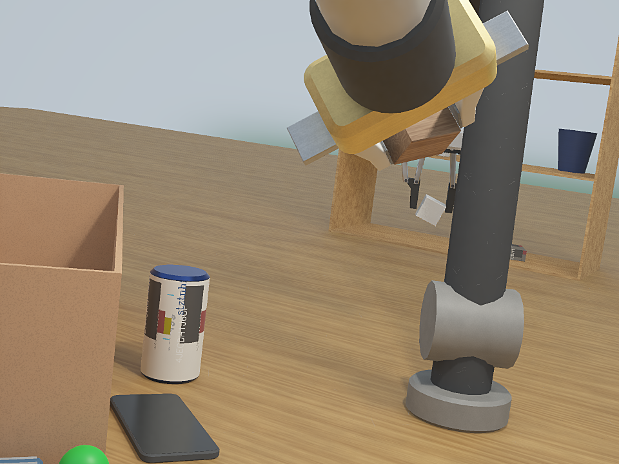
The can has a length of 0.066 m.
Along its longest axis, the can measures 0.066 m.
